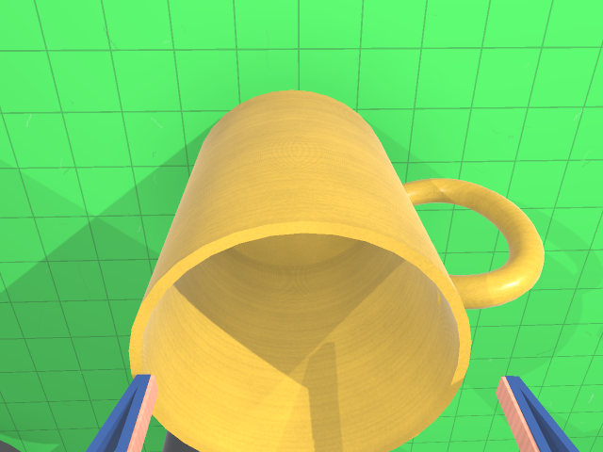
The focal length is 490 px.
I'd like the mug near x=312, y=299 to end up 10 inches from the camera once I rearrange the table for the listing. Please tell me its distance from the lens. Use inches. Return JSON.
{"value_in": 8.6}
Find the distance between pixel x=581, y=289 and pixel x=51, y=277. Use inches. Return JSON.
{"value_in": 10.8}
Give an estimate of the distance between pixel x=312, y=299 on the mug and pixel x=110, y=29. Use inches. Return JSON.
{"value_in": 5.4}
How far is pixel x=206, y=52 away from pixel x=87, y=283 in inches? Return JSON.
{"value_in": 5.2}
